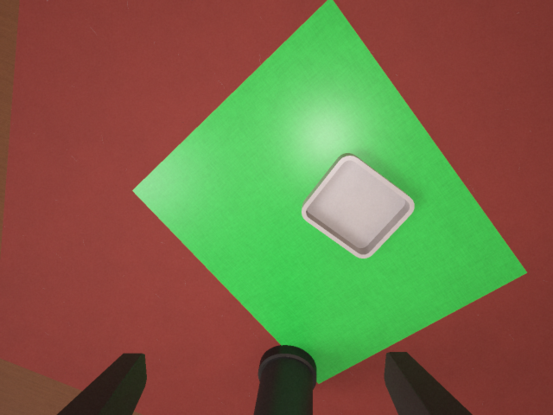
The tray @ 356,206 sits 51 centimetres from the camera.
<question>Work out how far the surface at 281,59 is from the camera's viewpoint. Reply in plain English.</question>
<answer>The depth is 45.6 centimetres.</answer>
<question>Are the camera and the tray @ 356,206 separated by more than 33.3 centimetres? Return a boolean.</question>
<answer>True</answer>
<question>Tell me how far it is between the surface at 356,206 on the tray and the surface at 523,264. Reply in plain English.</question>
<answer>It comes to 29.8 centimetres.</answer>
